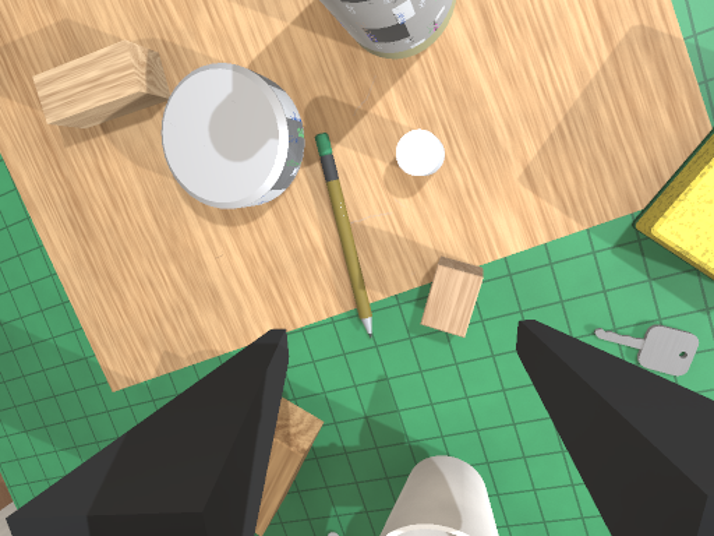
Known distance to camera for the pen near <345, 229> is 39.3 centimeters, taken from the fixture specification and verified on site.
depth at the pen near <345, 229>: 39.3 centimeters
